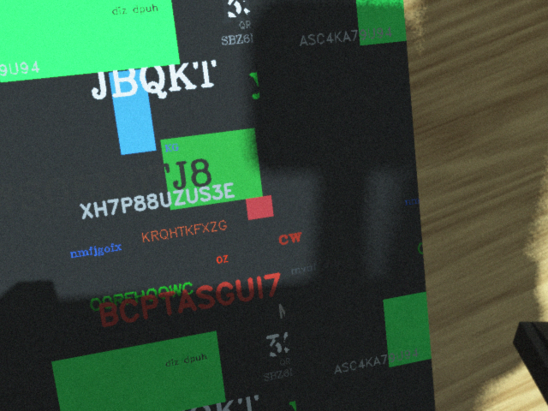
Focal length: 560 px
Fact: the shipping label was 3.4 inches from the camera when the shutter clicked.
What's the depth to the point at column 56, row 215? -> 5.3 inches
